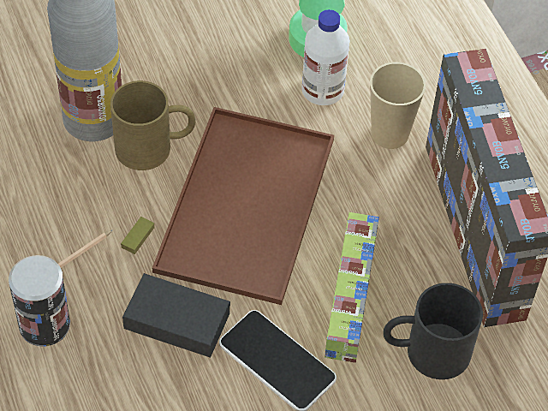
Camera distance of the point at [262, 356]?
I'd estimate 1.89 metres.

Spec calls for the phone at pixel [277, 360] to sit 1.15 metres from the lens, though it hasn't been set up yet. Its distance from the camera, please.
Somewhere near 1.88 metres.

